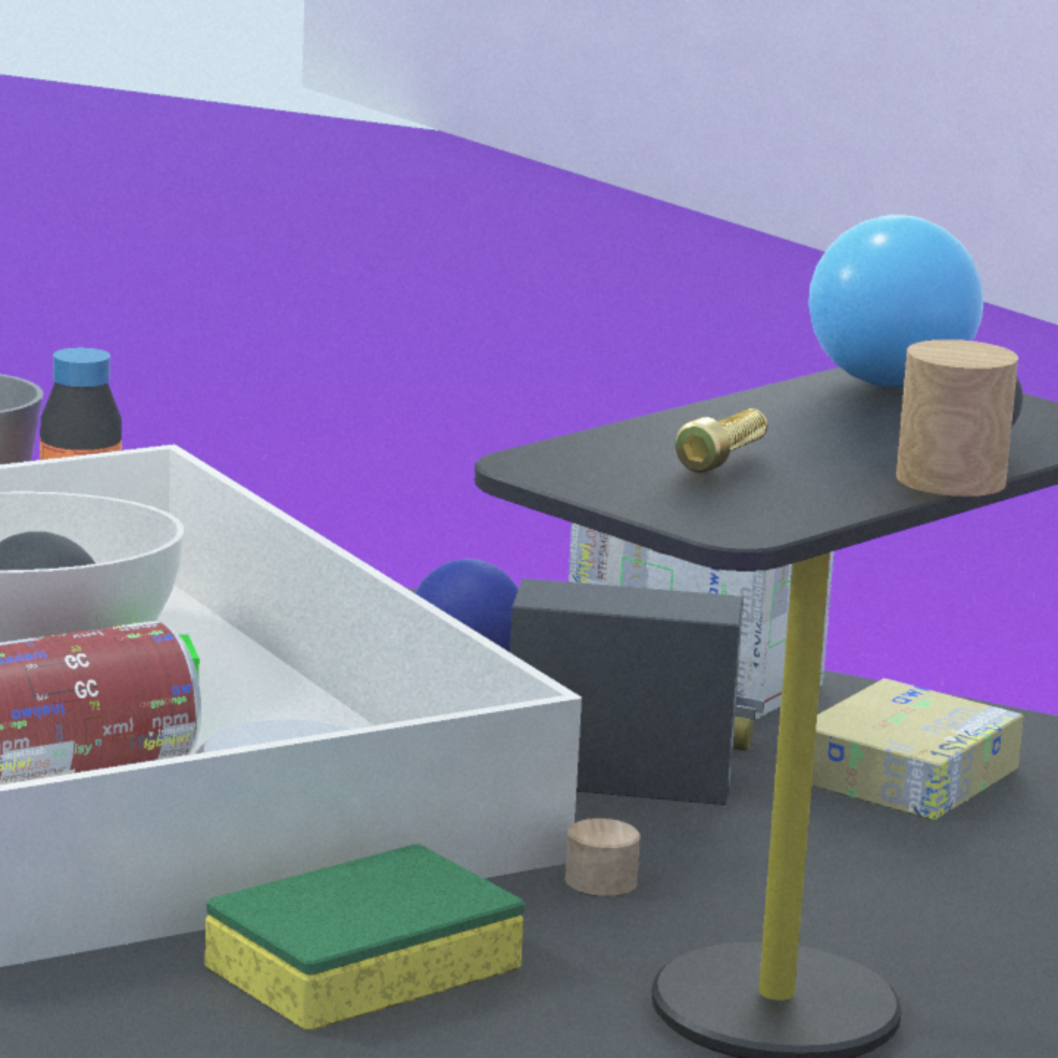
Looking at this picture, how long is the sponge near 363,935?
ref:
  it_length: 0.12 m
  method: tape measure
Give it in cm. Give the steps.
Actual size: about 12.0 cm (your figure)
So the length is 12.0 cm.
